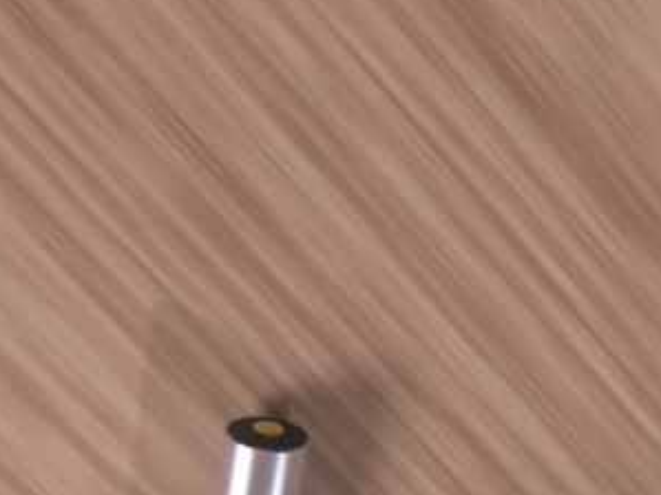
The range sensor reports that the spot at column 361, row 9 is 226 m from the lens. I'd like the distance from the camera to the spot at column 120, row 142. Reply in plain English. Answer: Close to 237 millimeters.
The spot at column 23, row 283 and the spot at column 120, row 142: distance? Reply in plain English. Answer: It comes to 37 millimeters.
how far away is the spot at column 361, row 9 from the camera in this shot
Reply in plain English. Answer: Roughly 226 millimeters. The 226 m figure must have the wrong number or unit.
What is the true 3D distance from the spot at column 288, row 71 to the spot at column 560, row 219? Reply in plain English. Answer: I get 62 millimeters.
